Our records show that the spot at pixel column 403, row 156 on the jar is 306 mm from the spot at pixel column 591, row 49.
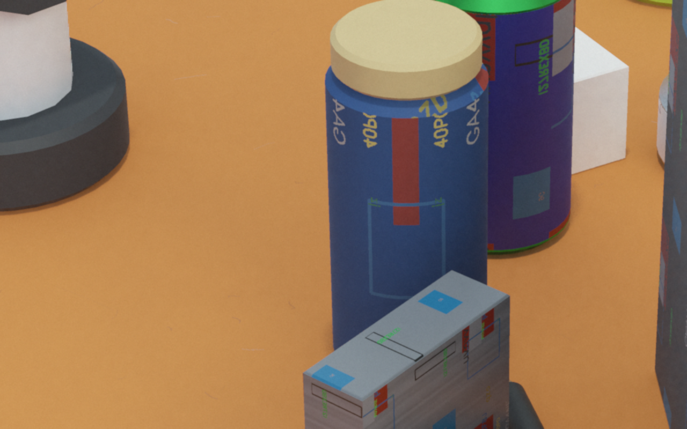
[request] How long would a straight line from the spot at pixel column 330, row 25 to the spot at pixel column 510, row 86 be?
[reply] approx. 335 mm
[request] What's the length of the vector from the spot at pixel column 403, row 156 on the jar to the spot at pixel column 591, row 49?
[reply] 306 mm
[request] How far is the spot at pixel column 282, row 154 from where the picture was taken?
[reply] approx. 1631 mm
